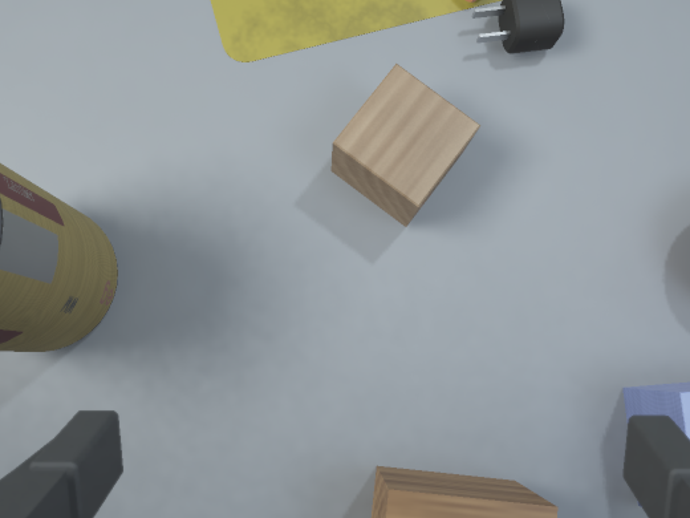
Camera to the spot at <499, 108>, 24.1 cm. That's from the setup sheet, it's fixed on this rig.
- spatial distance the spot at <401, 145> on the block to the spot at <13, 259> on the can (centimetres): 10.8
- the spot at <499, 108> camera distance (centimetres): 24.1
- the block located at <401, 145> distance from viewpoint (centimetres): 20.5
